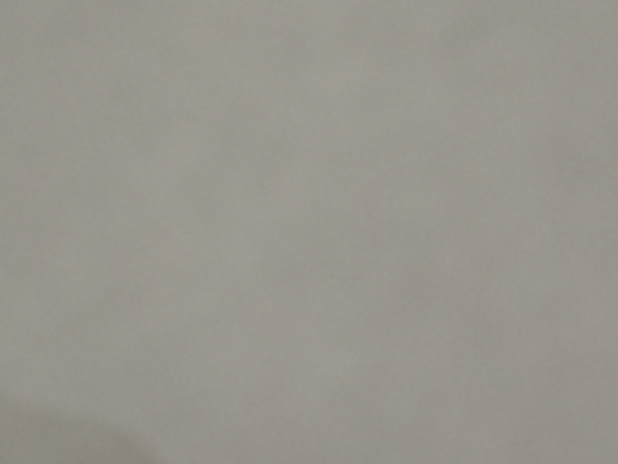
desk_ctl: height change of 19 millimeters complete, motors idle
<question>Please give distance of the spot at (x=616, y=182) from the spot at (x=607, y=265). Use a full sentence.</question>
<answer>In the real scene, the spot at (x=616, y=182) and the spot at (x=607, y=265) are separated by 13 millimeters, point to point.</answer>
